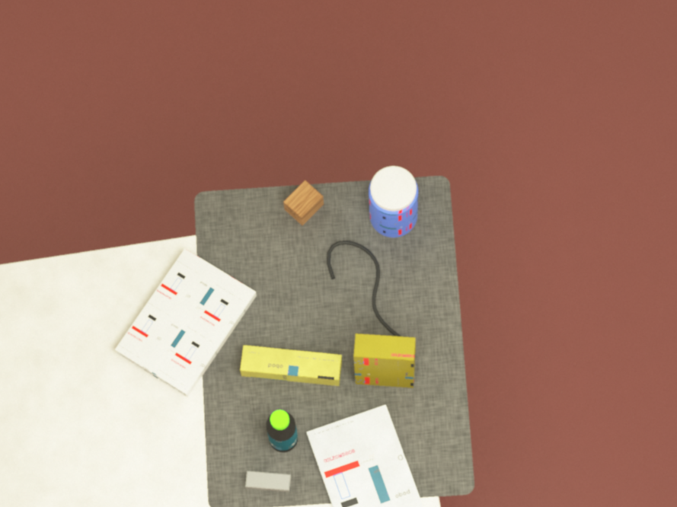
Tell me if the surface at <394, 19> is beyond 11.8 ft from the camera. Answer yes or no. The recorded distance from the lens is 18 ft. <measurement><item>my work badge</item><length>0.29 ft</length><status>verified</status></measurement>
Yes.
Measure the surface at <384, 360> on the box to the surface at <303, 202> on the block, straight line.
1.3 ft.
